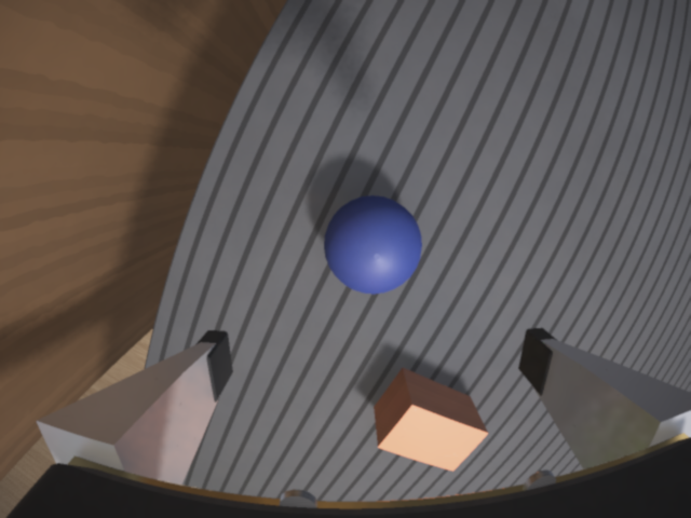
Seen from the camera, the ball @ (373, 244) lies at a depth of 19.8 cm.
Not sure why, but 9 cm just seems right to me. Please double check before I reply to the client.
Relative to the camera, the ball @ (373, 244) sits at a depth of 19.8 cm.
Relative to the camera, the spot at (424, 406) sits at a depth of 24.3 cm.
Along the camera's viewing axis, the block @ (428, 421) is 24.1 cm out.
